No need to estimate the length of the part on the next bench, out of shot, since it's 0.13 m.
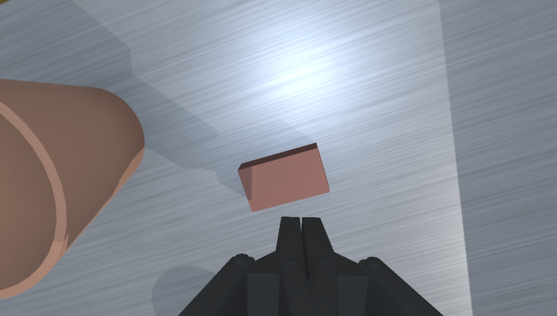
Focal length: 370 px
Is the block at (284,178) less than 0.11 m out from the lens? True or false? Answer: false
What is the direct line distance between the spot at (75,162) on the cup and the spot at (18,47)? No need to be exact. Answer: That's roughly 0.1 m.
